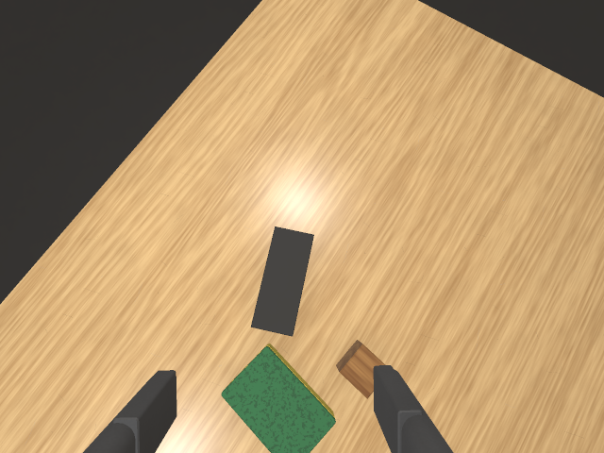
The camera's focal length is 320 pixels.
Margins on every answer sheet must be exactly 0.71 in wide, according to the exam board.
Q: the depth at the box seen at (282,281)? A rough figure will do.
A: It's roughly 15 in from the lens.
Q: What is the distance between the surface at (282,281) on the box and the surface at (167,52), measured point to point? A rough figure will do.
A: It's about 49 in.
